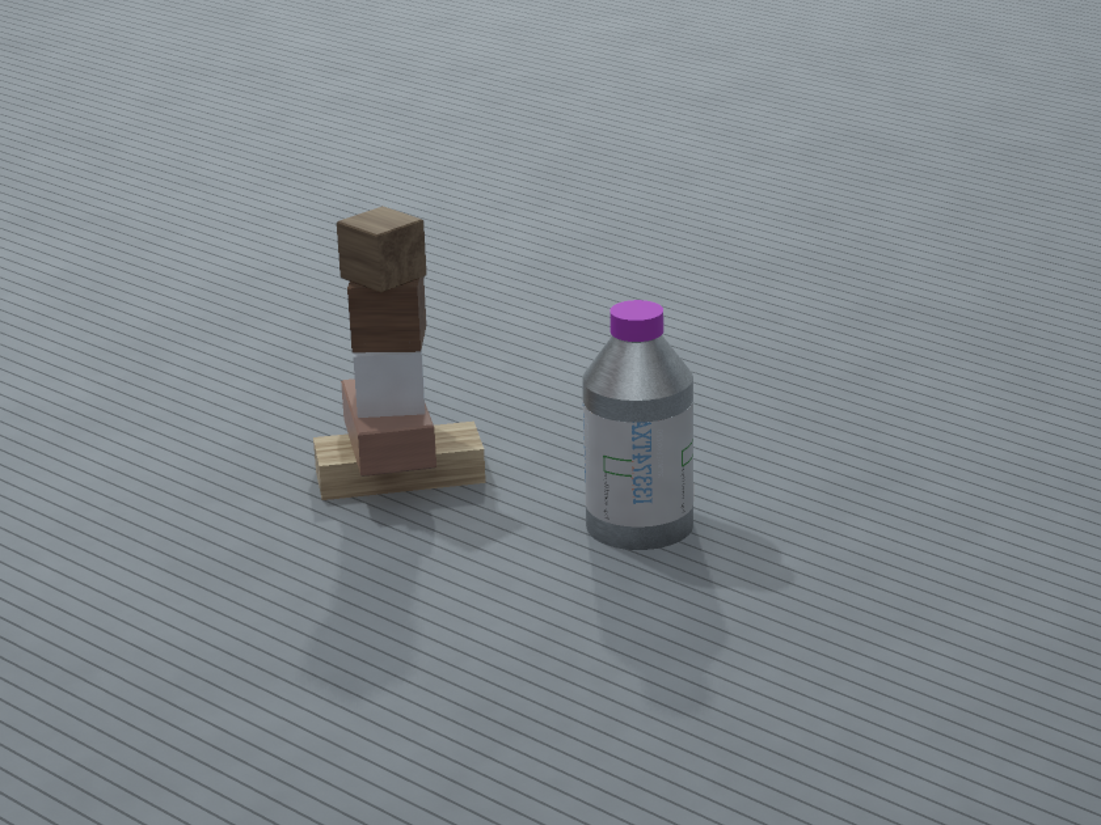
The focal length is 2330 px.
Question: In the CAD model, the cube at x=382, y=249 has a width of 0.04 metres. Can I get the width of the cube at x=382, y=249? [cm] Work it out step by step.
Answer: Actual span = 4.0 cm (given)
So the width is 4.0 cm.
